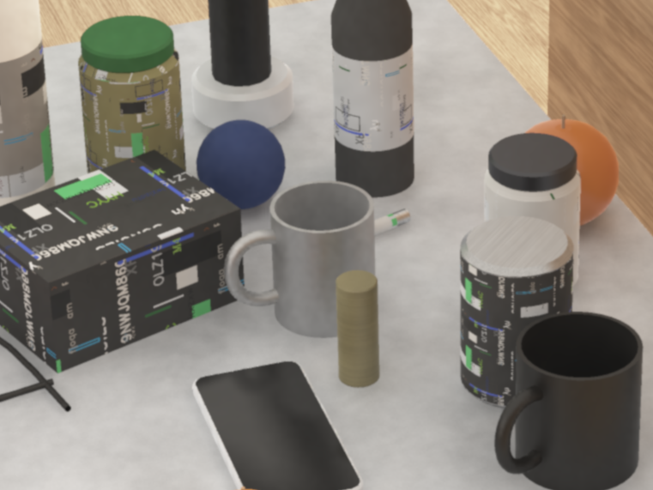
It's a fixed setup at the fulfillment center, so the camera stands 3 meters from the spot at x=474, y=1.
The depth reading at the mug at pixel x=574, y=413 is 1.3 meters.
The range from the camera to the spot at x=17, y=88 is 1.4 meters.
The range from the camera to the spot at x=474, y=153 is 1.6 meters.
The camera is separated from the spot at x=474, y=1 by 3 meters.
